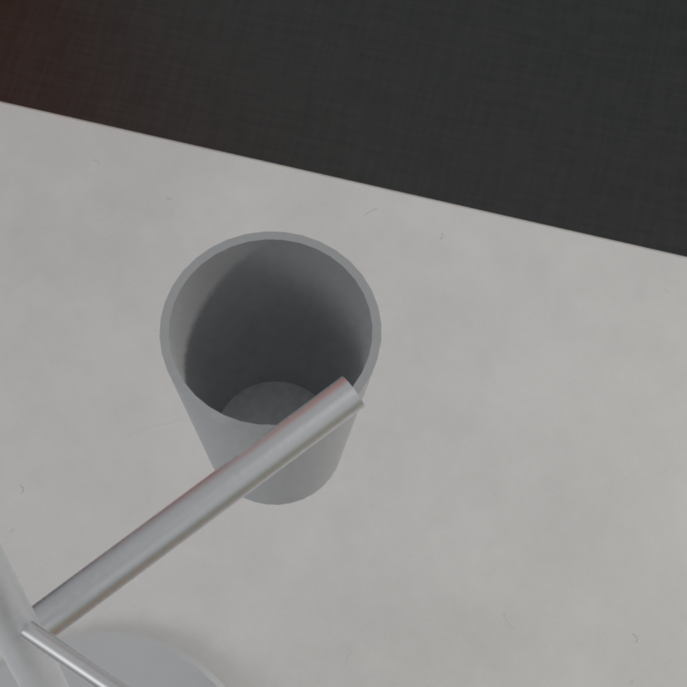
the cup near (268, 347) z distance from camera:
709 mm
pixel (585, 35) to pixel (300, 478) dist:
1138 mm
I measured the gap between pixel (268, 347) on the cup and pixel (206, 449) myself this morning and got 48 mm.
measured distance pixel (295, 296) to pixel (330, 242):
268 mm
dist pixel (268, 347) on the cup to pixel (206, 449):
48 mm
